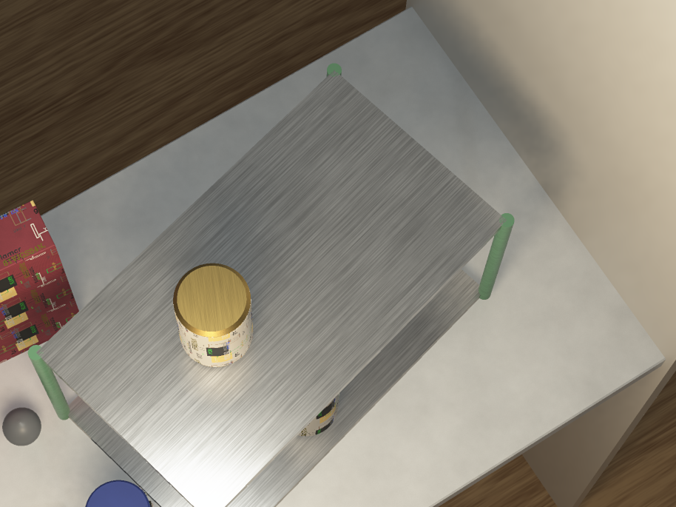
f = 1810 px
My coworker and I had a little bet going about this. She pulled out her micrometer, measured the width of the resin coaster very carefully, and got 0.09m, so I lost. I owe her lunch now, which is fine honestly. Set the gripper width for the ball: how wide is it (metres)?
0.04
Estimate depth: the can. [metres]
1.71
